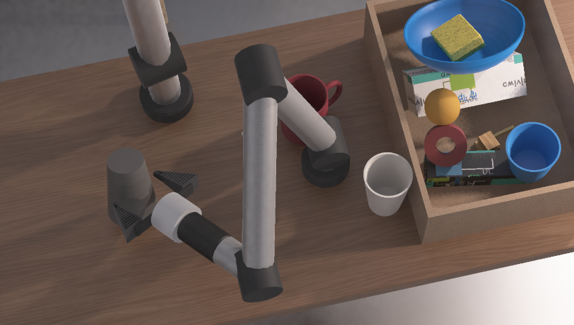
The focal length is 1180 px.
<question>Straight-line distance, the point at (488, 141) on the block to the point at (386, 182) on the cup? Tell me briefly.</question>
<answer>Approximately 0.18 meters.</answer>
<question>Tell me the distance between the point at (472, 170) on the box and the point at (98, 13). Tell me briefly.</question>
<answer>About 1.3 meters.</answer>
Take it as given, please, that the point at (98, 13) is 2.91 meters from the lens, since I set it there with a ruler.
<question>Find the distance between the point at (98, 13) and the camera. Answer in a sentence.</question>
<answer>It's 2.91 meters away.</answer>
